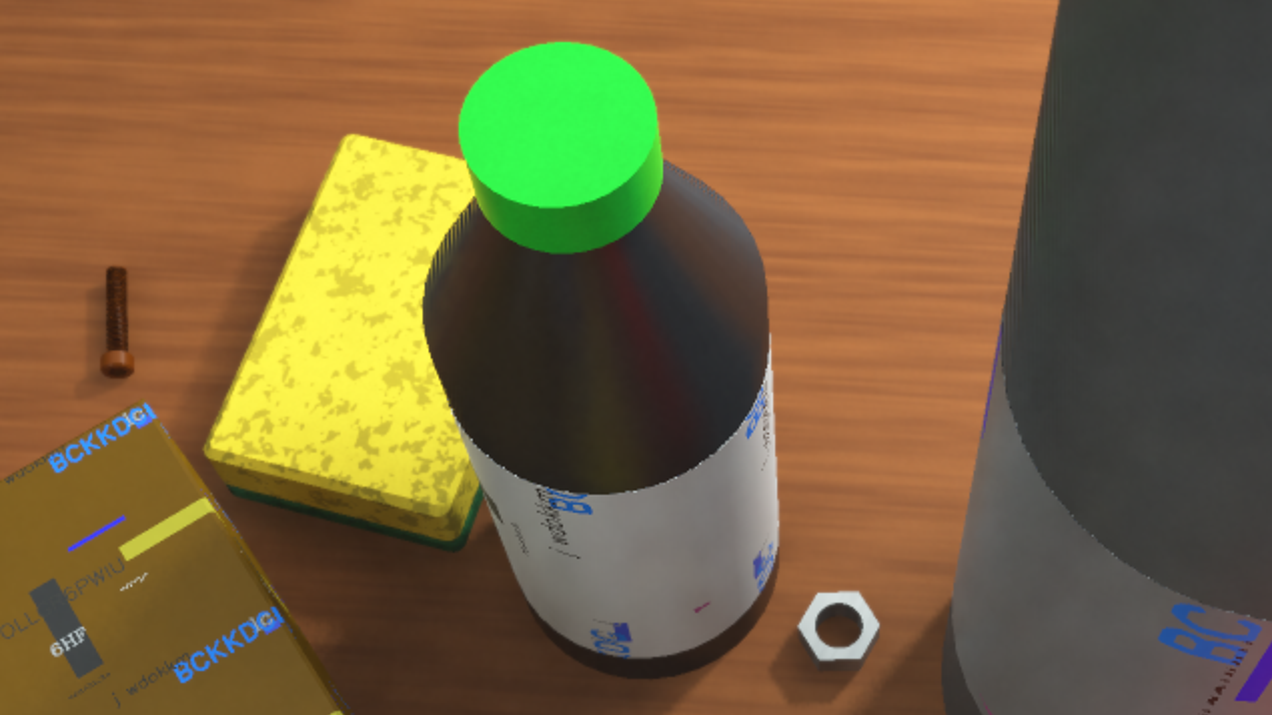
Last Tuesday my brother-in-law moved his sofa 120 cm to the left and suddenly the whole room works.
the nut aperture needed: 1.8 cm
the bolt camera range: 46.5 cm
